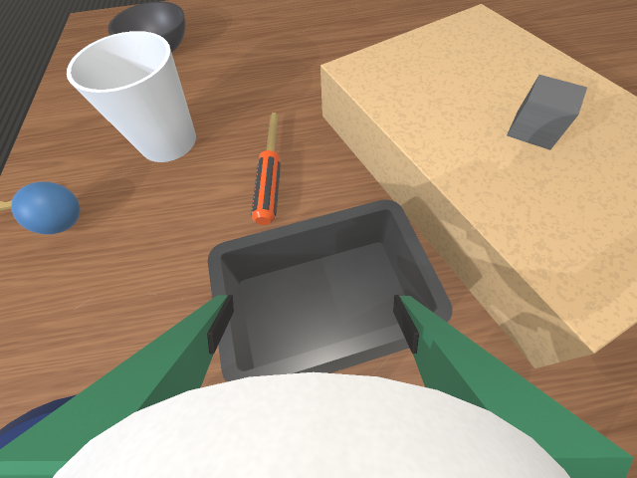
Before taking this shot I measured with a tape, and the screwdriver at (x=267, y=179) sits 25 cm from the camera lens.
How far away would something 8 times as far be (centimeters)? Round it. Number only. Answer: 200
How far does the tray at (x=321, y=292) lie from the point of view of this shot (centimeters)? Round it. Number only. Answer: 22
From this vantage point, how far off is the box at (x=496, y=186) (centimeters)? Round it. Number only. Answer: 20
